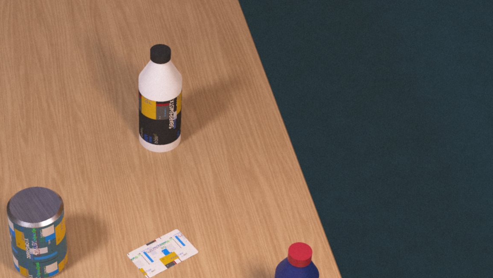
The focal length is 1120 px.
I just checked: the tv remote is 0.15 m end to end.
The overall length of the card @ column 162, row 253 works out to 0.08 m.
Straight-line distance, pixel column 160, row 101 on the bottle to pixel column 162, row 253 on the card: 0.23 m.
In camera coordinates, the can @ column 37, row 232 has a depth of 1.45 m.
